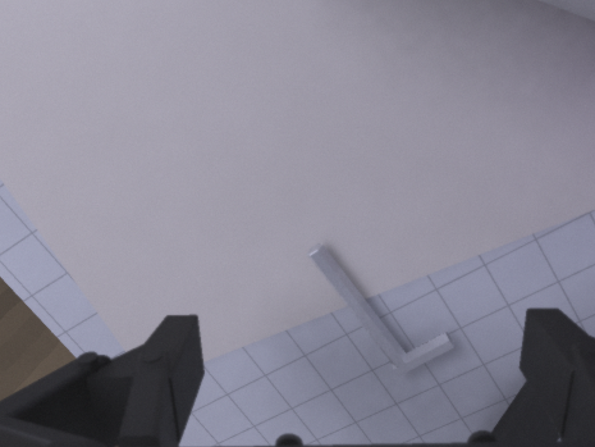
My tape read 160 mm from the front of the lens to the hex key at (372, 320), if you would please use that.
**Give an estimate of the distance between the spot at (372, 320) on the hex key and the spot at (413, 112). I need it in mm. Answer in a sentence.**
The distance from the spot at (372, 320) on the hex key to the spot at (413, 112) is 64 mm.

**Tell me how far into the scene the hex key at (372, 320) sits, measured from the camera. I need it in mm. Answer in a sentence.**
The depth at the hex key at (372, 320) is 160 mm.

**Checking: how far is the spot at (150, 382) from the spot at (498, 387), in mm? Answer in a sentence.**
Measured in 3D, the distance from the spot at (150, 382) to the spot at (498, 387) is 122 mm.

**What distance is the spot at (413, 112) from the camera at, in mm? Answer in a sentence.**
The z-distance from the camera to the spot at (413, 112) is 140 mm.

